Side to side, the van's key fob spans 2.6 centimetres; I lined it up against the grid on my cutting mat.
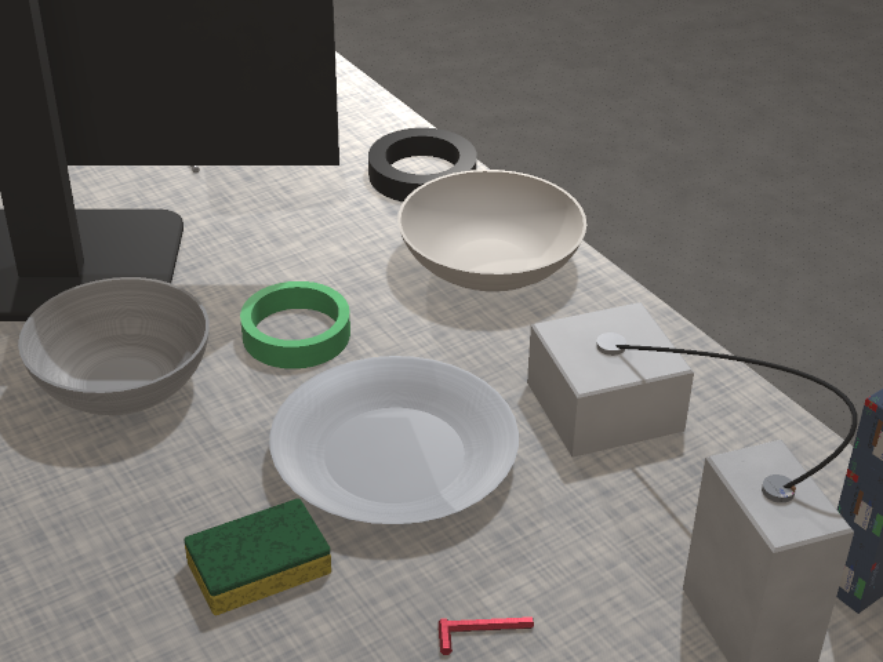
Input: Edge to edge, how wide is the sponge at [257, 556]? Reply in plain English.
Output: Close to 6.2 centimetres.
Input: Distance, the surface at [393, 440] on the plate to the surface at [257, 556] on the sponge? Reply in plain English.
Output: 17.4 centimetres or so.
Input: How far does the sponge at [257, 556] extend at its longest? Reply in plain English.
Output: 9.3 centimetres, roughly.
